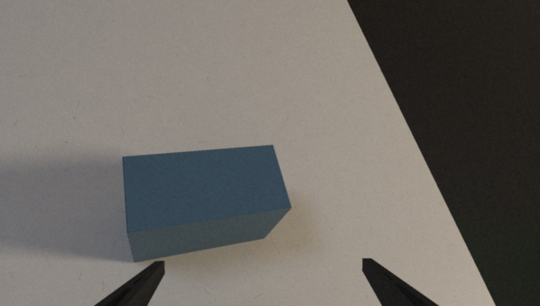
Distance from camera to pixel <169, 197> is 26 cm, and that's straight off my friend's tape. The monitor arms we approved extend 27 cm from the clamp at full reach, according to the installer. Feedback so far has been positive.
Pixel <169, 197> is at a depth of 26 cm.
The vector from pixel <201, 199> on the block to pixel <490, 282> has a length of 216.7 cm.
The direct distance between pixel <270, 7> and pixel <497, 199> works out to 229.7 cm.
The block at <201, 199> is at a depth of 26.6 cm.
